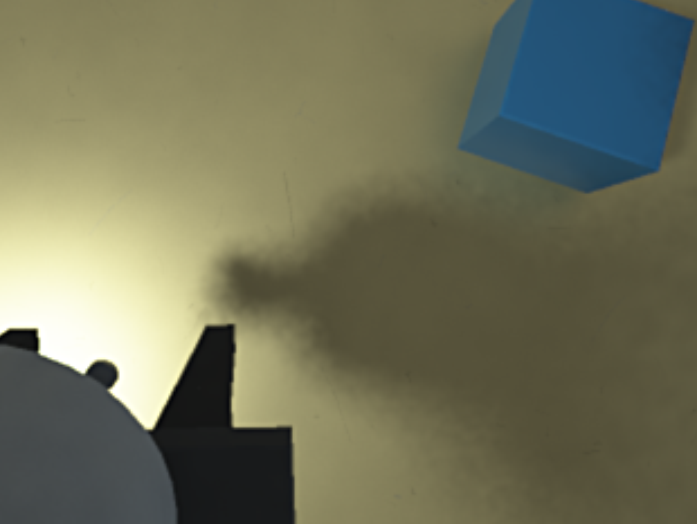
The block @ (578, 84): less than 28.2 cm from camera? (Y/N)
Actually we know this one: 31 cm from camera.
N
